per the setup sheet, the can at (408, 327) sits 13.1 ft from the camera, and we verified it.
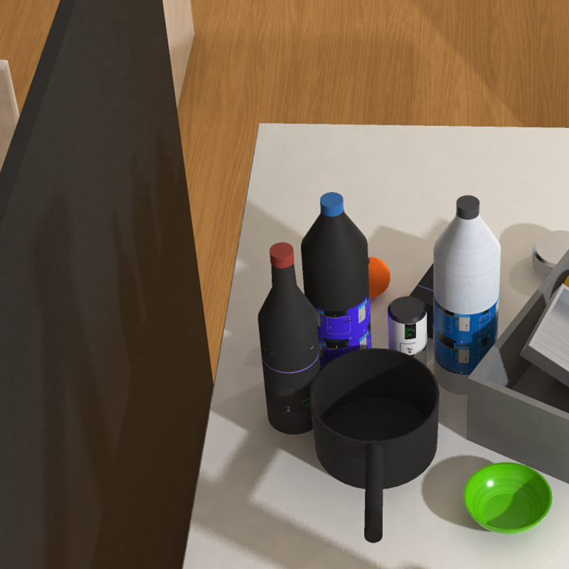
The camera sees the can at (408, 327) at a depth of 13.1 ft.
